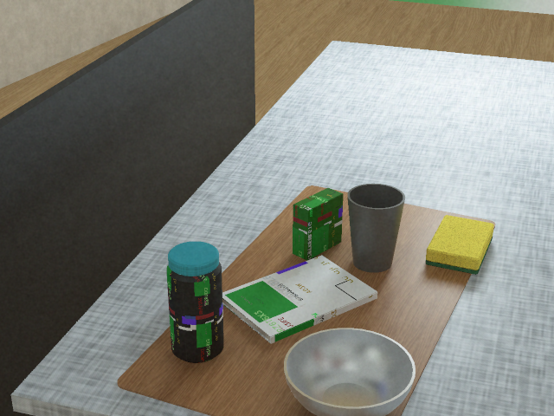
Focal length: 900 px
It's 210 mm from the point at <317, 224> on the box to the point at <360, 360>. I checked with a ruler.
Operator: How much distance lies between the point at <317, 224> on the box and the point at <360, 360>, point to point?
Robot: 210 mm
